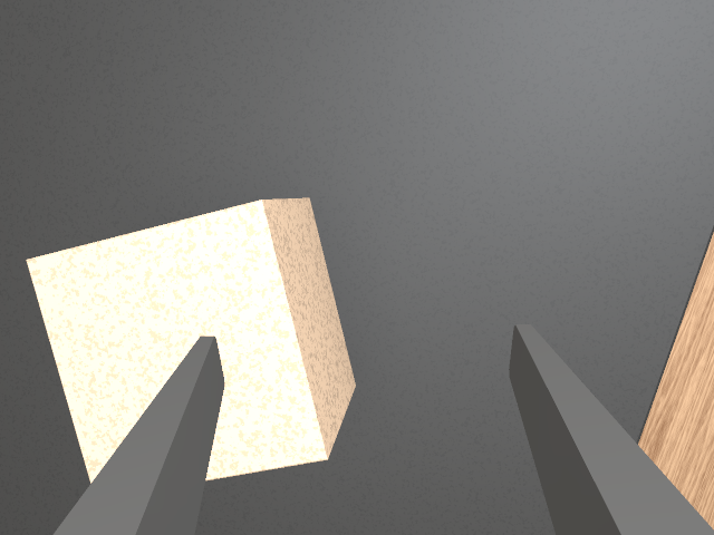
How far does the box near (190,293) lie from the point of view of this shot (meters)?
0.244 meters
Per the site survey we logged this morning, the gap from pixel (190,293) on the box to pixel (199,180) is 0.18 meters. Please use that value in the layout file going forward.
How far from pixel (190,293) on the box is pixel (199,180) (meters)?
0.18 meters
